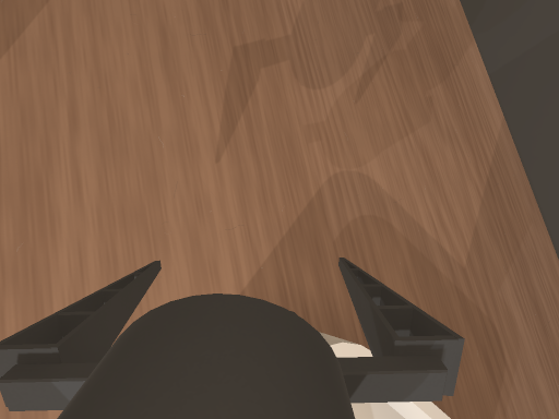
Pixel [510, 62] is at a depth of 46.1 centimetres.
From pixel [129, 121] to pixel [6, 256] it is 10.8 centimetres.
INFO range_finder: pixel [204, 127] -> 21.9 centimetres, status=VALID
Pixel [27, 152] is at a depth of 17.2 centimetres.
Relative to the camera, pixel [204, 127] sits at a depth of 21.9 centimetres.
